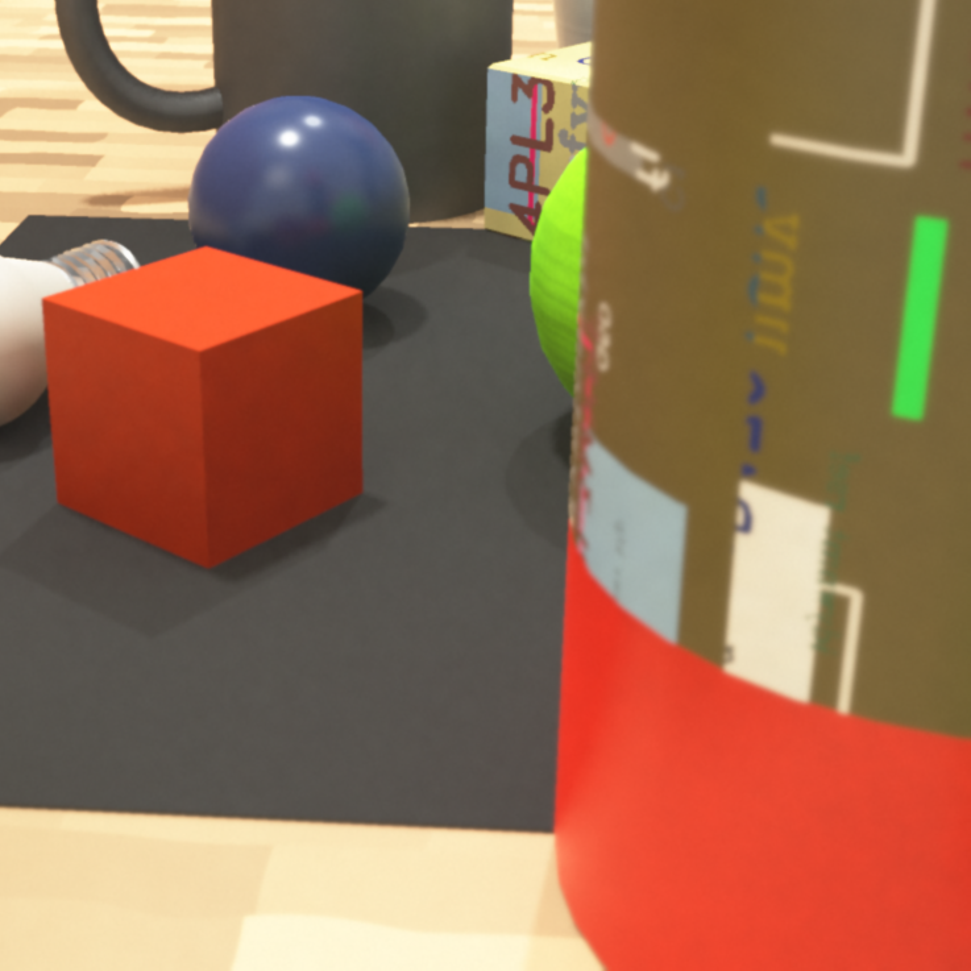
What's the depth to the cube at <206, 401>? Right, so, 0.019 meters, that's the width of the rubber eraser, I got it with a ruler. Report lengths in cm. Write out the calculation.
True span ≈ 4.6 cm
Endpoints: (52, 419), (362, 395)
Span in the image = sqrt((362 - 52)^2 + (419 - 395)^2) = 311 px
Focal length ≈ 1750 px
Distance from the camera = focal length * true span / span in the image = 1750 * 4.6 / 311 = 25.9 cm
